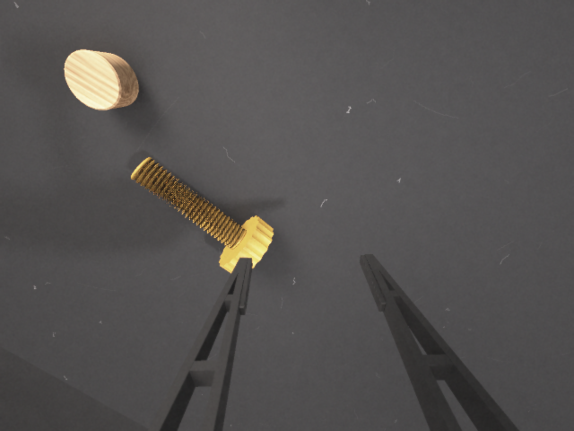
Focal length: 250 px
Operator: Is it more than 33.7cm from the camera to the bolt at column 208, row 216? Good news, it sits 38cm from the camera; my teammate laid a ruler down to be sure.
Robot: Yep.
